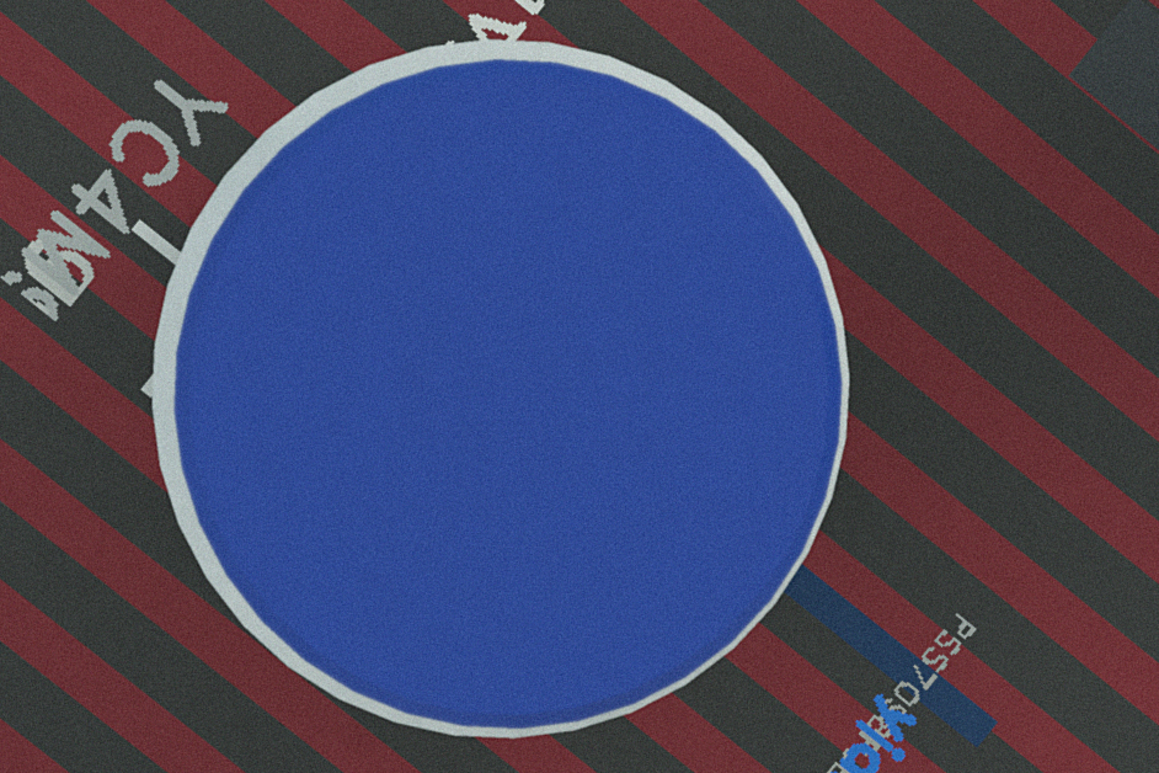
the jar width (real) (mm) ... 87
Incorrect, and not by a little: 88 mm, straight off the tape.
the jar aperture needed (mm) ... 88
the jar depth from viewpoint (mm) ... 417
